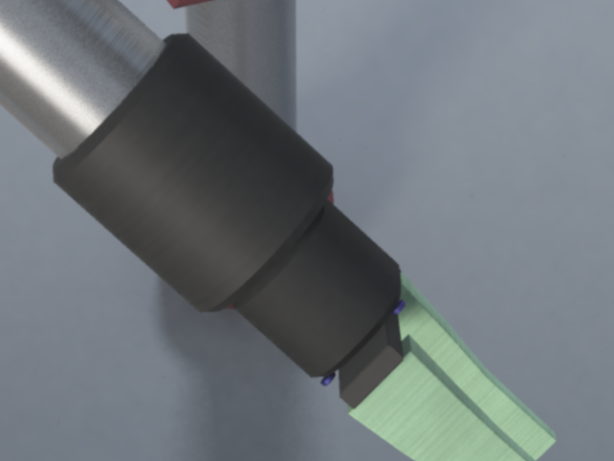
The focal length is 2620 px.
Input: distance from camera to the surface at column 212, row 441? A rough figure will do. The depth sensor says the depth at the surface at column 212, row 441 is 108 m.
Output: Roughly 108 cm. The 108 m figure must have the wrong number or unit.
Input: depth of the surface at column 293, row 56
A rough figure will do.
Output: Maybe 105 cm.
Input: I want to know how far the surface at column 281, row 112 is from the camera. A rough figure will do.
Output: Depth: 106 cm.
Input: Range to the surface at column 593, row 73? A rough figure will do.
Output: Around 122 cm.
